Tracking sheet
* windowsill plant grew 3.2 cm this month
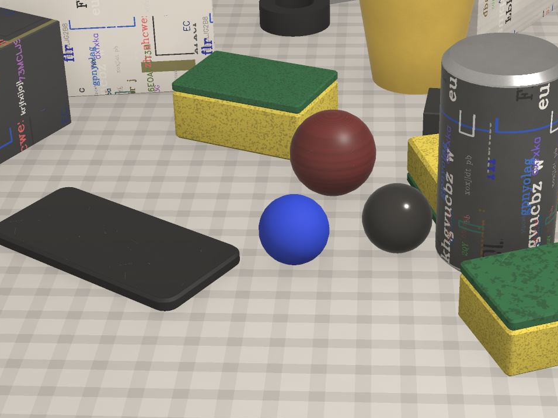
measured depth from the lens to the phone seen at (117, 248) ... 74.2 cm
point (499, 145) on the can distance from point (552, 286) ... 7.8 cm
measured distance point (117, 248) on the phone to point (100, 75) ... 23.2 cm
